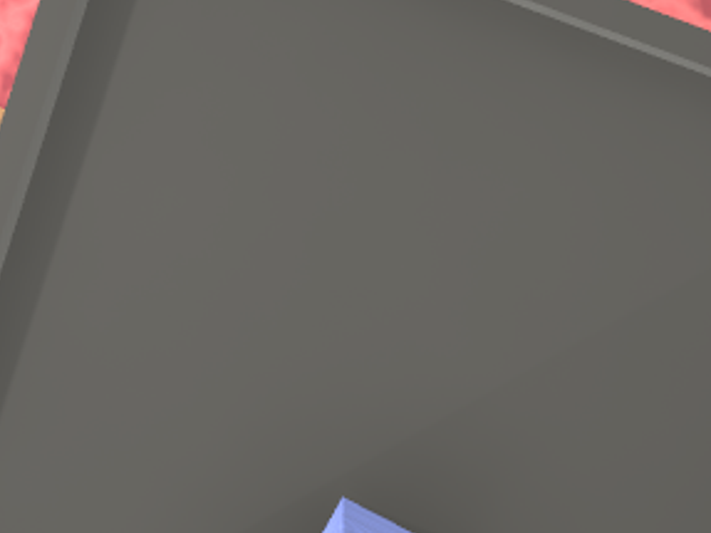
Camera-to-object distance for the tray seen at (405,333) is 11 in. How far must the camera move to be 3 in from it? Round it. 8 in
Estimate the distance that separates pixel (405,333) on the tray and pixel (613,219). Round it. 2 in
